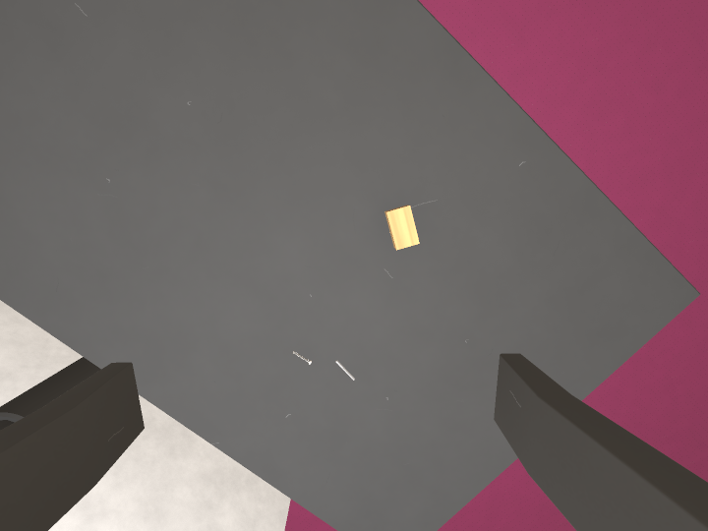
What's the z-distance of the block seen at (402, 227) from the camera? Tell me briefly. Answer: Roughly 324 millimetres from the viewpoint.
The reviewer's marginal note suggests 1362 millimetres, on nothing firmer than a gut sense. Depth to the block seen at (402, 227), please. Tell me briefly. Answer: Somewhere near 324 millimetres.
